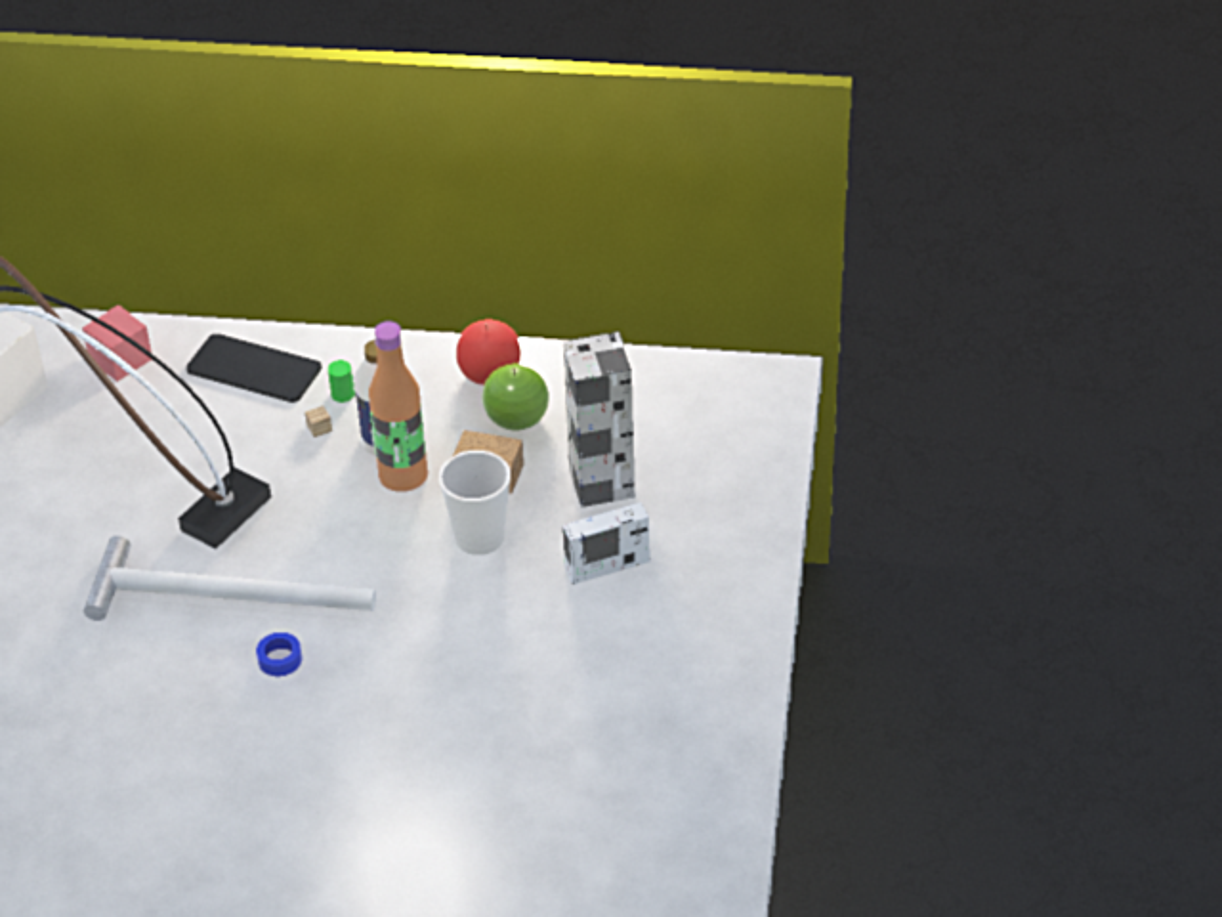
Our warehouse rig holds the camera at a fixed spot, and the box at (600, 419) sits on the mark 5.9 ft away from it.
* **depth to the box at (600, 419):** 5.9 ft
